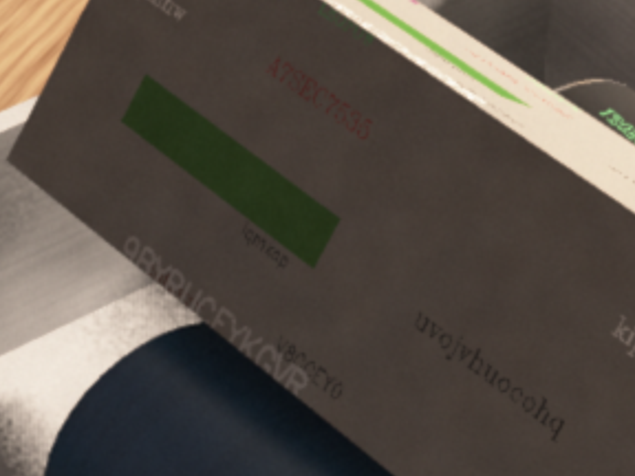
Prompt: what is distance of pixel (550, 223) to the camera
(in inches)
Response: 24.5 inches

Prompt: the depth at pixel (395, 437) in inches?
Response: 25 inches

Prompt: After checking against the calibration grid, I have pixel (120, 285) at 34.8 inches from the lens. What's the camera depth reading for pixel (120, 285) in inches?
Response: 34.8 inches

